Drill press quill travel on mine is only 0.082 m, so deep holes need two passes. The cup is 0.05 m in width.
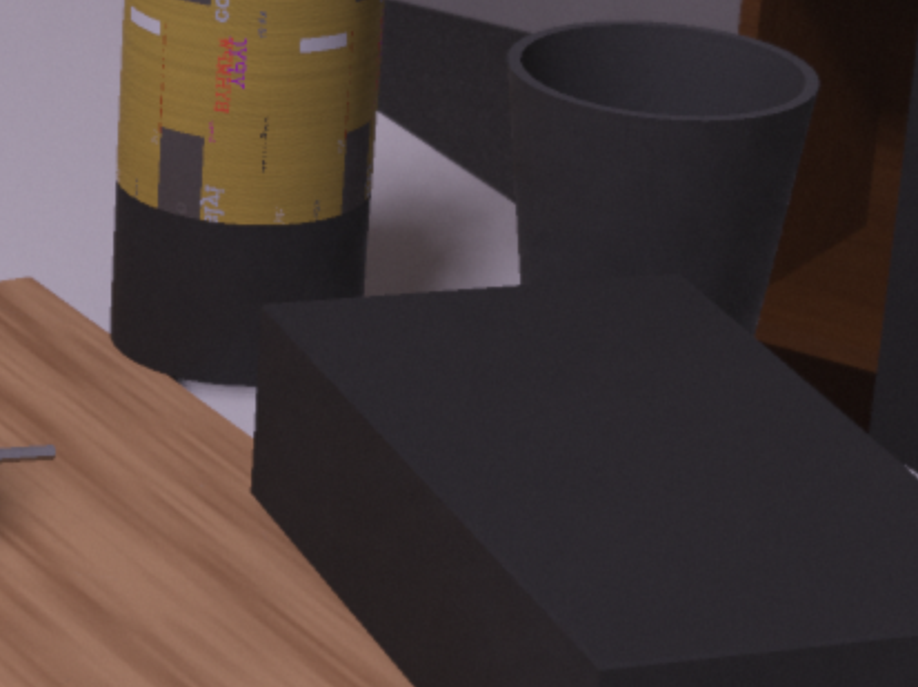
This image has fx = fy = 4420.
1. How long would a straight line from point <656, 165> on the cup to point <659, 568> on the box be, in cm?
Straight line: 13.3 centimetres.
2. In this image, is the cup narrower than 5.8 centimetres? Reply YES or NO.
YES.
